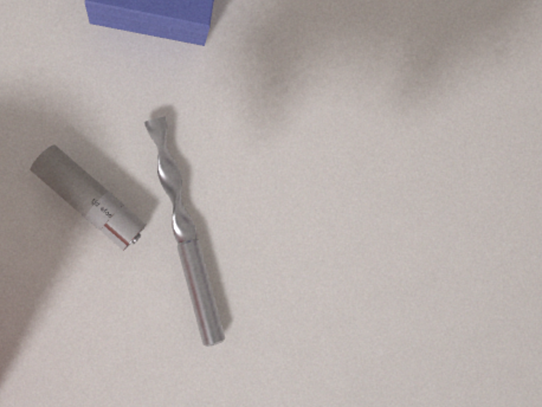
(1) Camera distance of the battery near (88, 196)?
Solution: 23 cm
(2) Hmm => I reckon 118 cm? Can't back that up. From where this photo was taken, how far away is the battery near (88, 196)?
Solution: 23 cm
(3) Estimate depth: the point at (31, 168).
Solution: 23 cm
